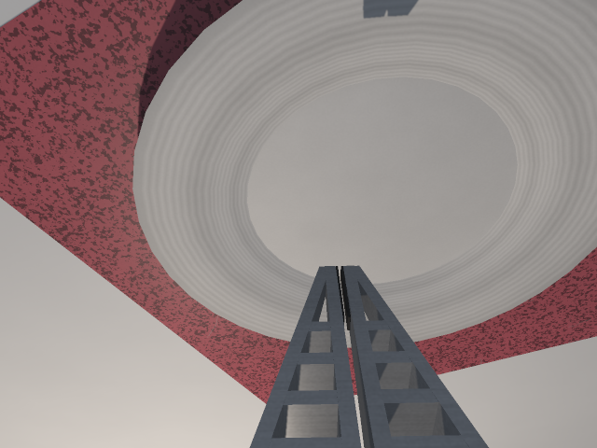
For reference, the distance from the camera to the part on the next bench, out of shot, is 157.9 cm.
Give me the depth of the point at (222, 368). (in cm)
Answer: 29.3 centimeters
